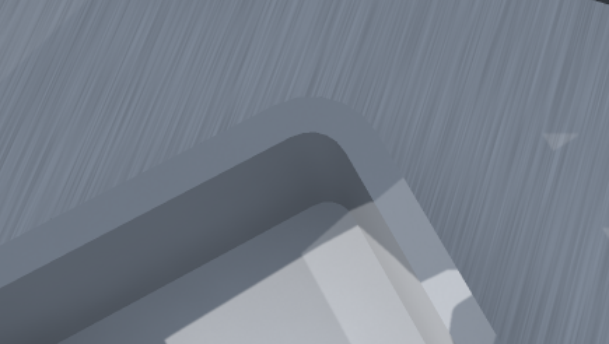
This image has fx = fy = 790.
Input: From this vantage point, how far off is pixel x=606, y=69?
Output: Approximately 23.3 cm.
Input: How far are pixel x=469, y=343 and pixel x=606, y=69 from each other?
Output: Approximately 12.1 cm.
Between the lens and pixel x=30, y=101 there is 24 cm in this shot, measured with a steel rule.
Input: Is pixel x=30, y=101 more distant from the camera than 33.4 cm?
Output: No.
